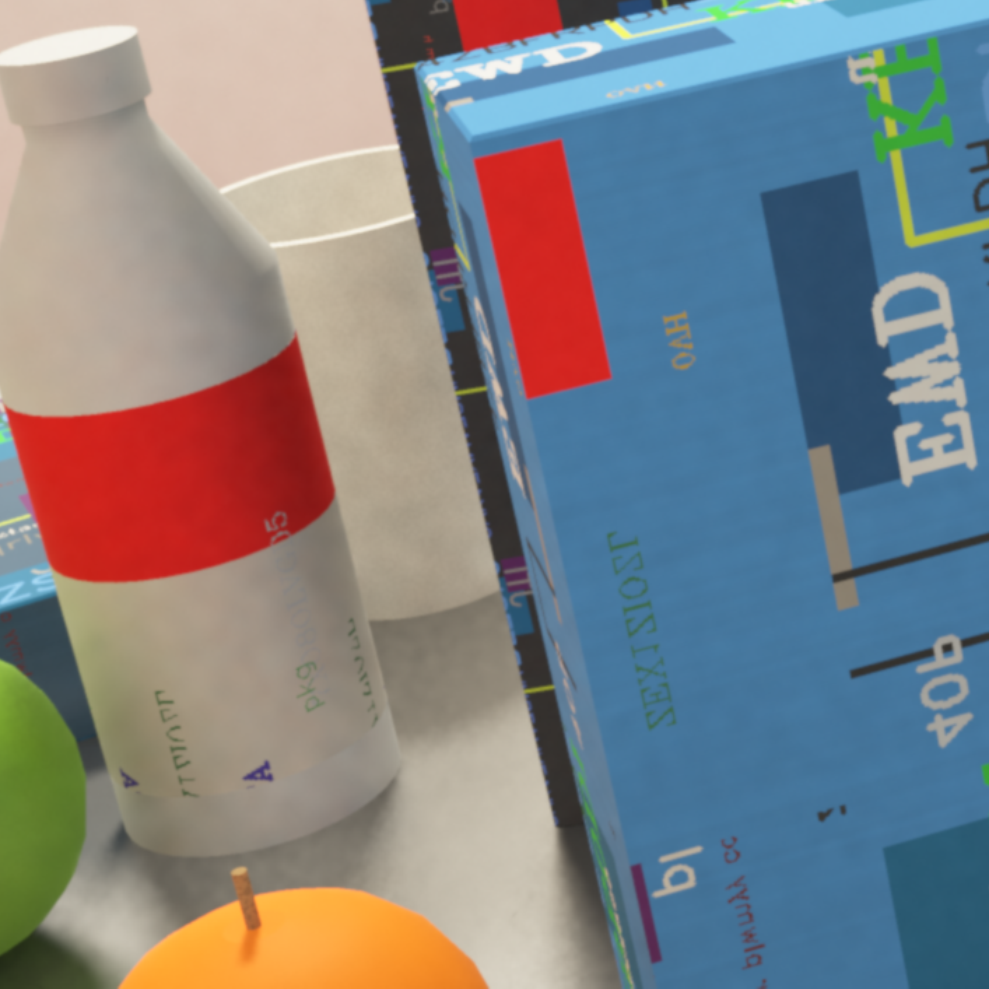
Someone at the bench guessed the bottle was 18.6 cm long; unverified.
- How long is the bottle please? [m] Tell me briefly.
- Around 0.181 meters, longest side.
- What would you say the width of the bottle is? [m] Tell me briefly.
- Something like 0.062 meters.
